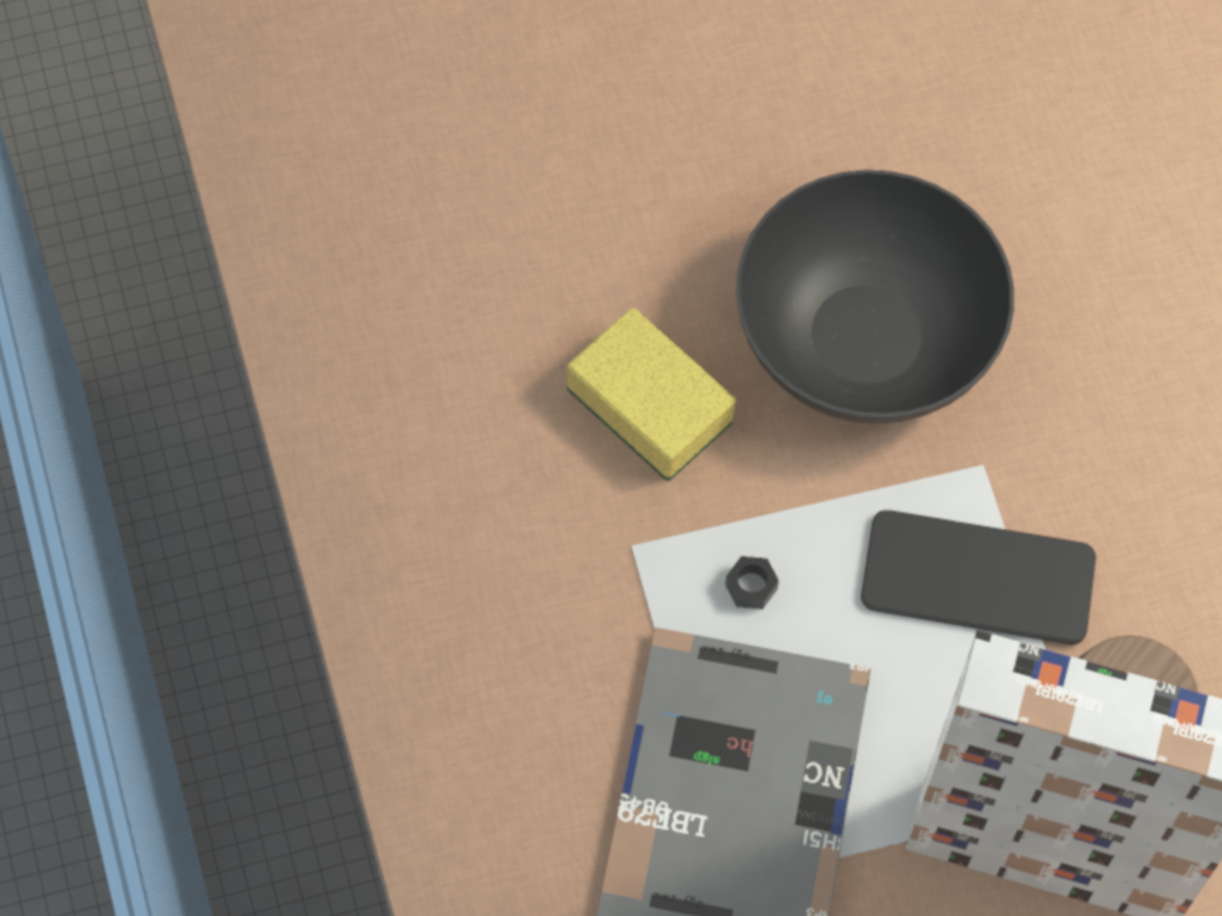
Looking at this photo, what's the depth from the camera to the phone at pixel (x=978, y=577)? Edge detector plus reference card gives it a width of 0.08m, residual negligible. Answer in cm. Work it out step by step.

True span ≈ 8.0 cm (your figure)
Edge pixels: (971, 626), (988, 526)
Apparent span = √((988 - 971)² + (626 - 526)²) = 101 px
Focal length ≈ 3080 px
Distance from the camera = focal length · true span / apparent span = 3080 · 8.0 / 101 = 244.0 cm
